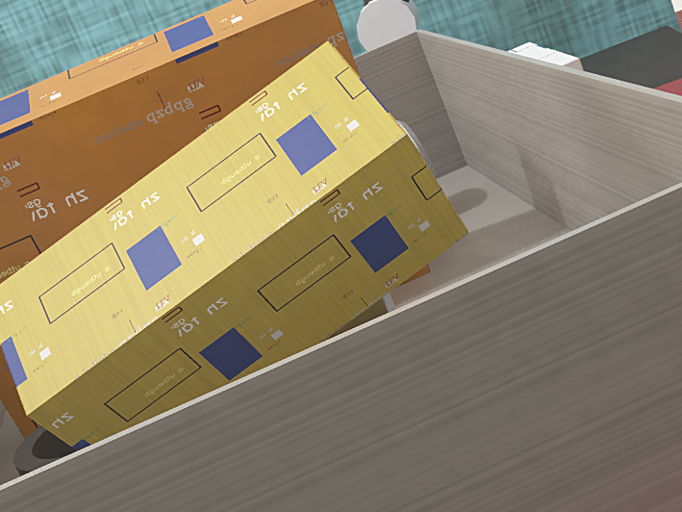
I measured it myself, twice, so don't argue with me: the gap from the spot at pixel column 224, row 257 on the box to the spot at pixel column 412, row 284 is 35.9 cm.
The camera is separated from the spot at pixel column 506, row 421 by 46.6 cm.
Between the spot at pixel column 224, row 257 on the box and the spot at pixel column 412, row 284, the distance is 35.9 cm.
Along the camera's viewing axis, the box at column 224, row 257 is 55 cm out.
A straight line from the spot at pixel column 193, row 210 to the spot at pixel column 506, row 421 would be 18.8 cm long.
